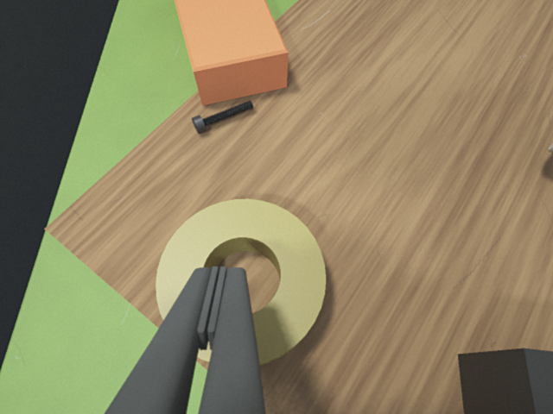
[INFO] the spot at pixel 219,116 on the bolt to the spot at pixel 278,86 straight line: 41 mm
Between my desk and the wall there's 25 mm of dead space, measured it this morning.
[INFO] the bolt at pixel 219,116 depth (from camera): 190 mm
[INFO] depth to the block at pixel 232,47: 183 mm
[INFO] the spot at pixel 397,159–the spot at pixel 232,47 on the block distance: 106 mm
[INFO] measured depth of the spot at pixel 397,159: 187 mm
